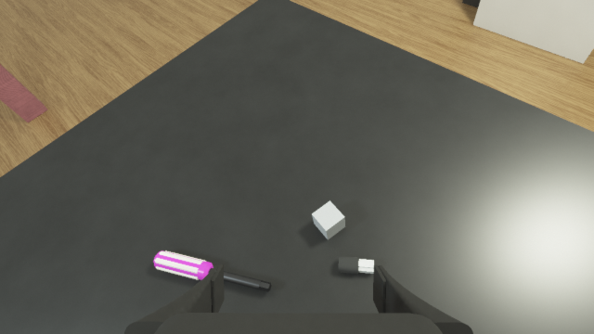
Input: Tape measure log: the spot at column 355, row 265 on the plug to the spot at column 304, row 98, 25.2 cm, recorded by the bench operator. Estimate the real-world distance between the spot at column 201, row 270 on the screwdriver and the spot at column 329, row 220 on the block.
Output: 14 cm
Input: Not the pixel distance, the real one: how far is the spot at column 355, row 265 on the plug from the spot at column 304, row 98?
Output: 25.2 cm
